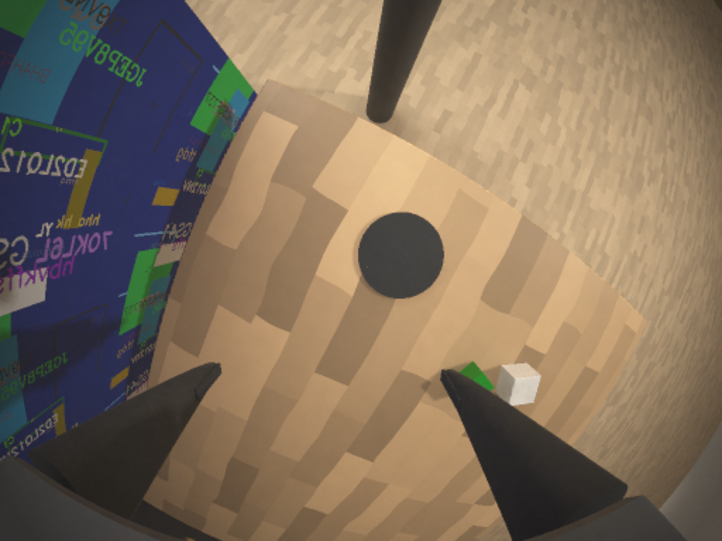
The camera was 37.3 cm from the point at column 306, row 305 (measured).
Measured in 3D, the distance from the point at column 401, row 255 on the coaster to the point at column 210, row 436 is 40.5 cm.
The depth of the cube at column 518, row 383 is 35.5 cm.
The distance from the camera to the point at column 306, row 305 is 37.3 cm.
